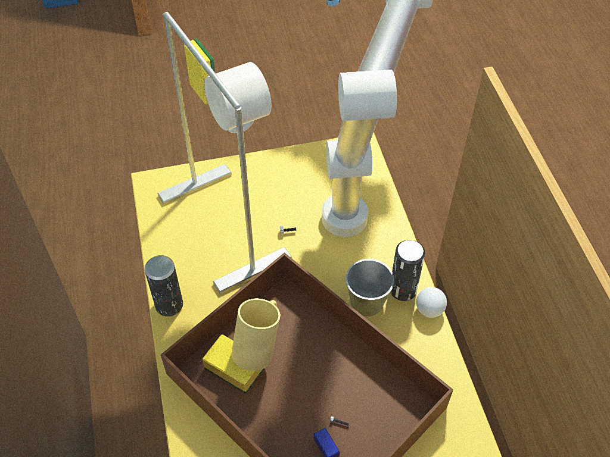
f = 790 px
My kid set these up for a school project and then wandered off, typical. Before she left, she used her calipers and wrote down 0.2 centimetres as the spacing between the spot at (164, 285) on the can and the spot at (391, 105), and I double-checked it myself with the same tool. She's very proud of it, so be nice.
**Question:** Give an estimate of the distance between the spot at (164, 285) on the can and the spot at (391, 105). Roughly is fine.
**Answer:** It looks closer to 53 centimetres, so I'd double-check that 0.2 centimetres.

